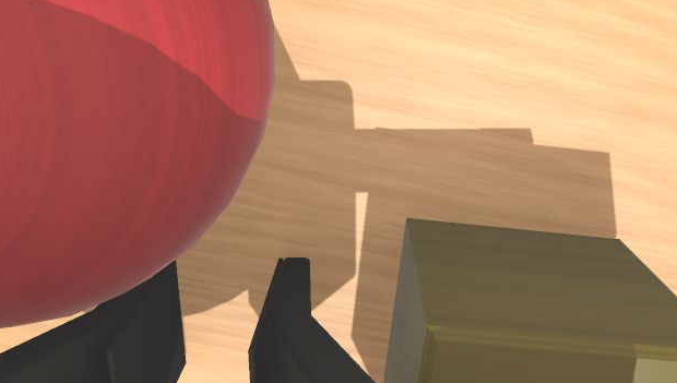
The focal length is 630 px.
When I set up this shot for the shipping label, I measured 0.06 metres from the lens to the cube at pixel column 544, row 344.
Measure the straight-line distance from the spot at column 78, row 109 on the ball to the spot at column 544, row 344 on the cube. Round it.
about 0.05 metres
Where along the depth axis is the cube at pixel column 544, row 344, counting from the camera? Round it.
0.06 metres
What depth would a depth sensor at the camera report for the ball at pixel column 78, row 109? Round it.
about 0.04 metres
